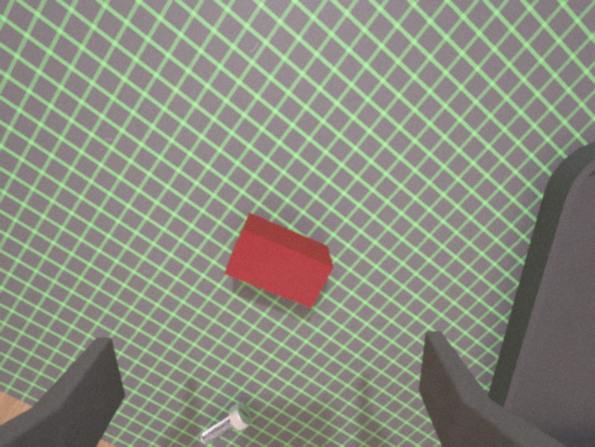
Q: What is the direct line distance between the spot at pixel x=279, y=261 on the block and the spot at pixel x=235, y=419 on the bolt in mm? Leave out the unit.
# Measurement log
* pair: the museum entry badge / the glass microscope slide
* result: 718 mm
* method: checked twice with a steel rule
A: 120
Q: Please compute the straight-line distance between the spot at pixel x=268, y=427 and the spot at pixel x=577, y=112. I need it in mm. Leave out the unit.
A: 262
